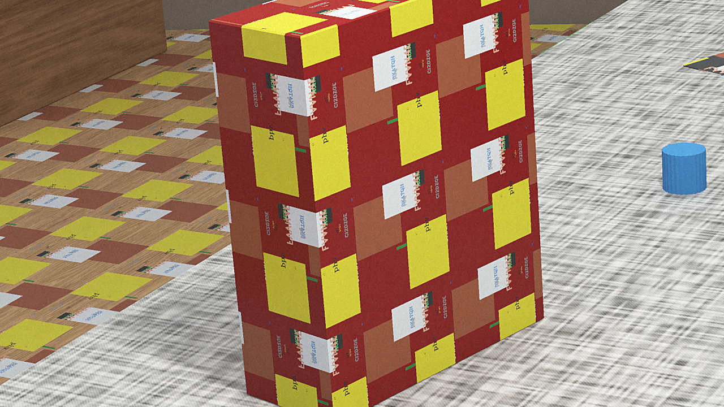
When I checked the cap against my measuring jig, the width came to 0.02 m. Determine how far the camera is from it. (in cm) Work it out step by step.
Real size ≈ 2.0 cm (as stated)
Edge pixels: (662, 168), (706, 168)
Size in the image = 706 - 662 = 44 px
Focal length ≈ 2040 px
Depth = focal length · real size / size in the image = 2040 · 2.0 / 44 = 92.7 cm
